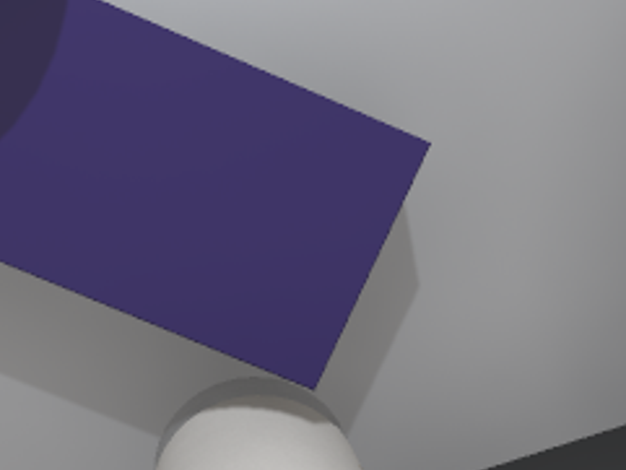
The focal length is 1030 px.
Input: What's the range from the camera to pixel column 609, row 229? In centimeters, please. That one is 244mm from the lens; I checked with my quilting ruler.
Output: 24.4
